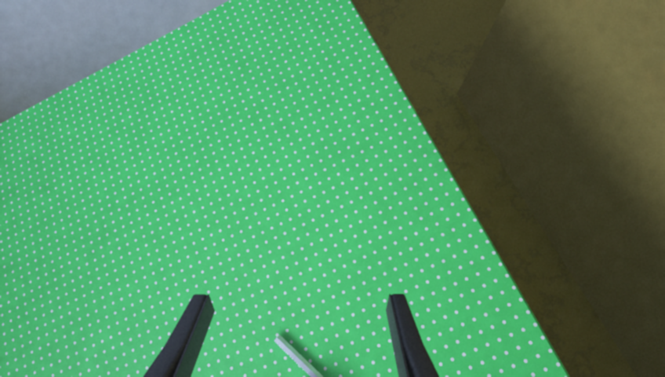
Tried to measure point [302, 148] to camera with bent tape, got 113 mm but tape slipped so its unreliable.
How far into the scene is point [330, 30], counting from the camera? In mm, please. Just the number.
276

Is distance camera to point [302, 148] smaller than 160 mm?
Nope.

